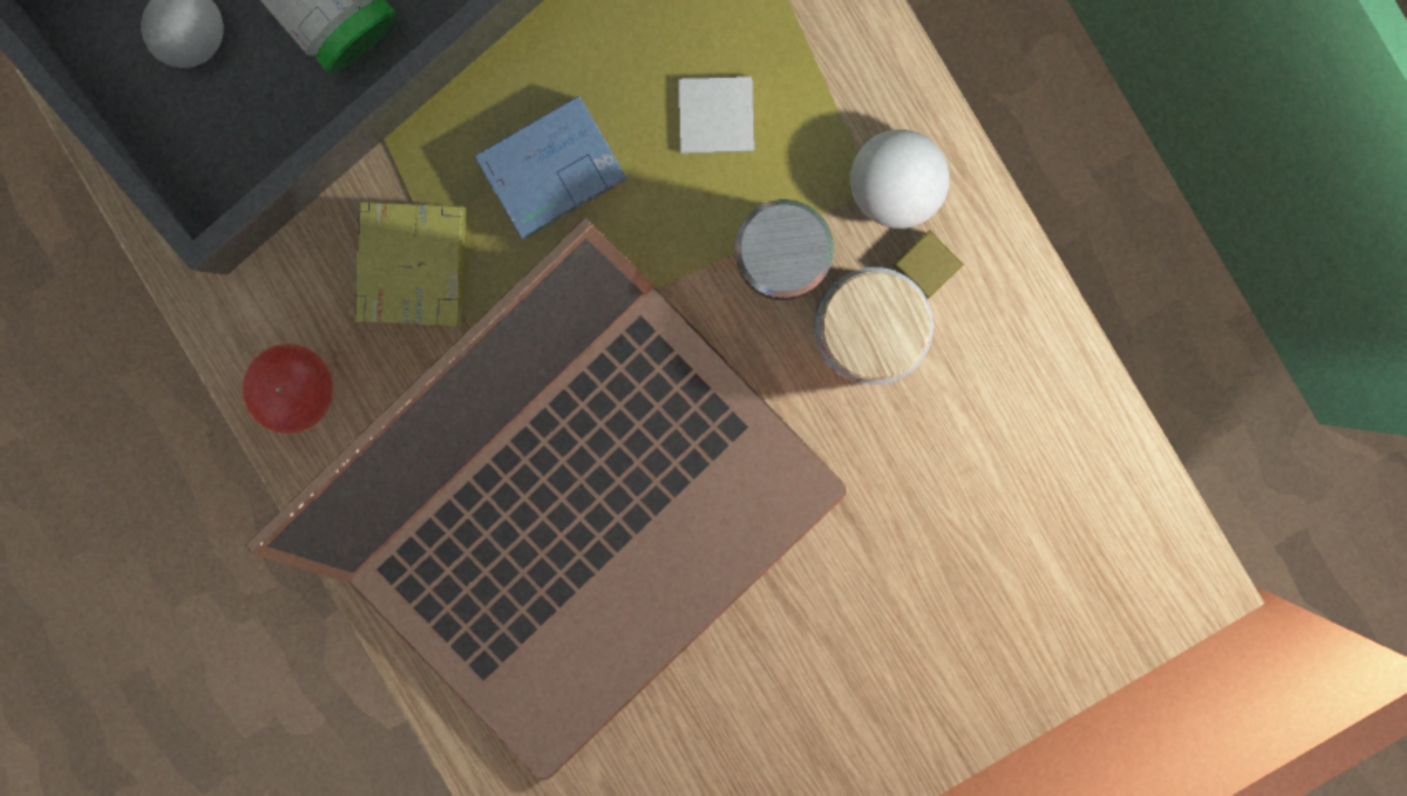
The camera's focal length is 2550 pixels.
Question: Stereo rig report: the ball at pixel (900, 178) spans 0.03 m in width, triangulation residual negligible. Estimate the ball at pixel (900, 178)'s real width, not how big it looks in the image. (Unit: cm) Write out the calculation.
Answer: Actual size = 3.0 cm, as given
So the width is 3.0 cm.
